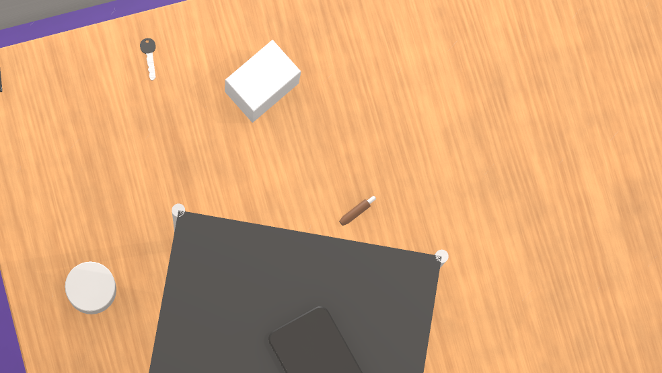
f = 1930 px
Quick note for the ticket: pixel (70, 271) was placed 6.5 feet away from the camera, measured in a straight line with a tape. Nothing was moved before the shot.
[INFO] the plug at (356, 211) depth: 6.7 feet
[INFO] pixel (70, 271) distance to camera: 6.5 feet
